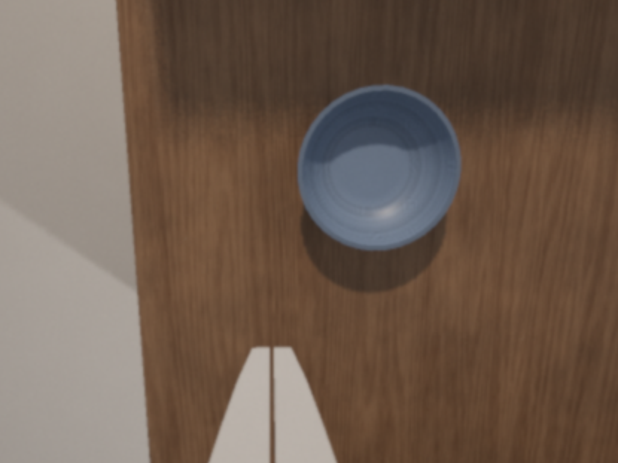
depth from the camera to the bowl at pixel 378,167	29.3cm.
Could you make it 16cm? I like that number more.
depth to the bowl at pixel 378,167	29.3cm.
